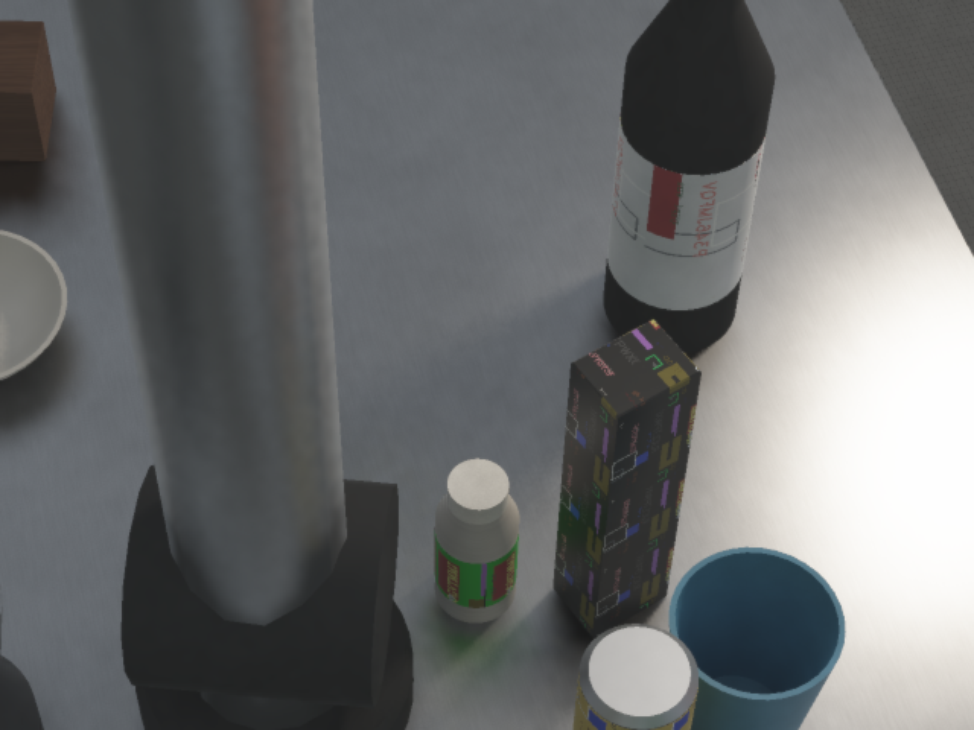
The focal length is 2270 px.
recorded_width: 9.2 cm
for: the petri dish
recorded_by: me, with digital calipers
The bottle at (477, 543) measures 4.1 cm across.
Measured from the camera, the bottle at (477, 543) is 111.1 cm away.
